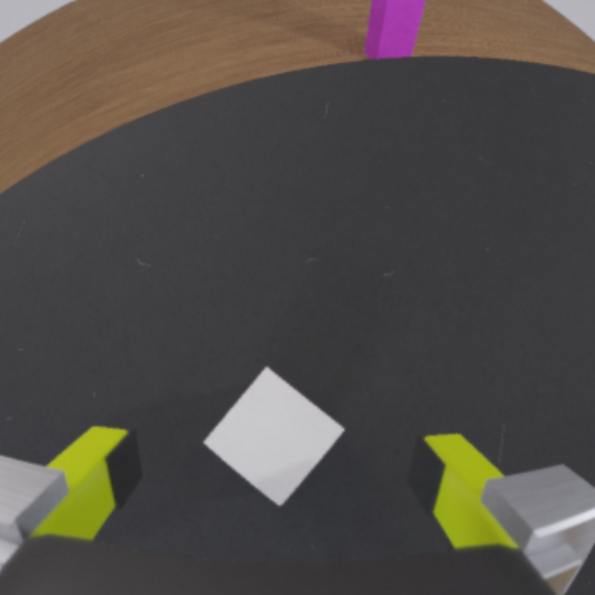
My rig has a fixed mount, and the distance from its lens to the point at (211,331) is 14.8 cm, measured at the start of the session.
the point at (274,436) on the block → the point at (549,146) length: 27.5 cm
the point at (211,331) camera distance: 14.8 cm
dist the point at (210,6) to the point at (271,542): 270 cm
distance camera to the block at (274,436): 10.3 cm
